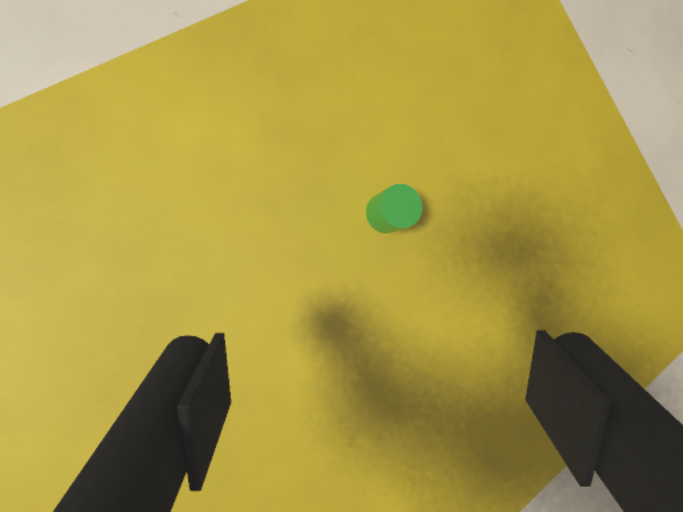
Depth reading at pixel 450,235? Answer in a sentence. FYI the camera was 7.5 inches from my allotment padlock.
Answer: In camera coordinates, pixel 450,235 has a depth of 8.1 inches.
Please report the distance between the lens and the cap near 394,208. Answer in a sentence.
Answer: The depth of the cap near 394,208 is 7 inches.
